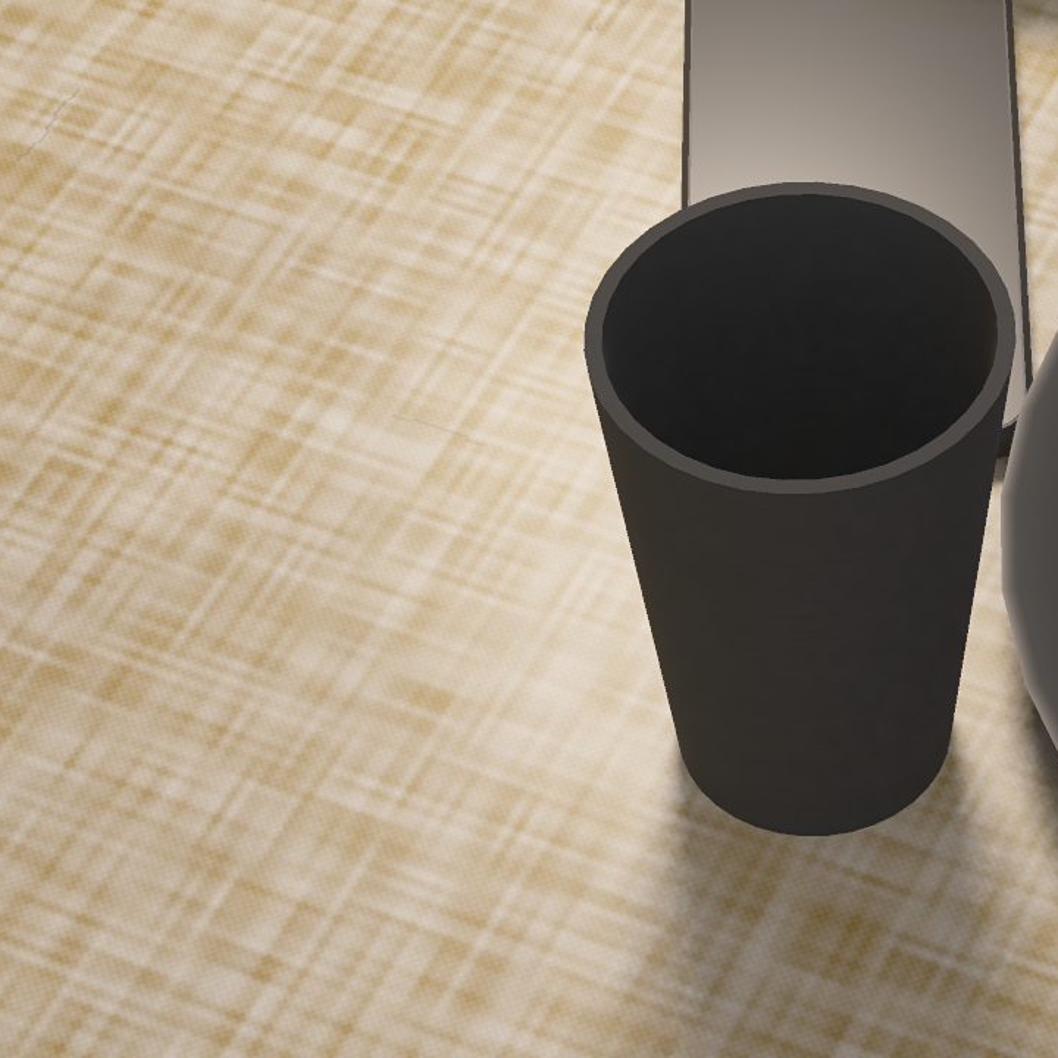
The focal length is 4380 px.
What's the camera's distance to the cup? 0.723 m
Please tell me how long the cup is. 0.118 m
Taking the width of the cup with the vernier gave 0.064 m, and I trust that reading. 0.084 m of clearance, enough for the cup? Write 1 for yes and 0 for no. 1
